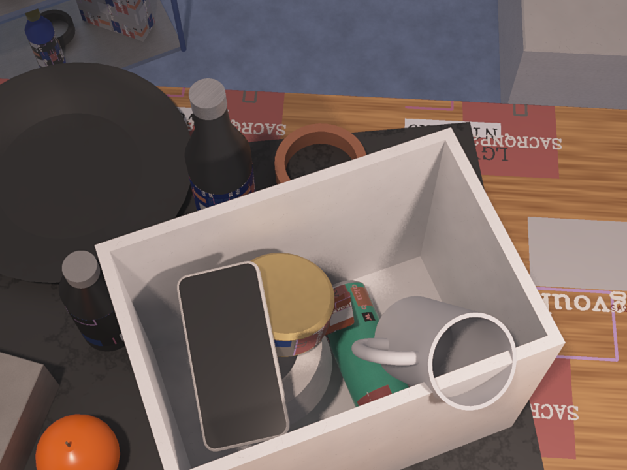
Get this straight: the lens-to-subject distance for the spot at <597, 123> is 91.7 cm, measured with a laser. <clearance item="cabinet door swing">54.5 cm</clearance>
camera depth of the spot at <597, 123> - 91.7 cm
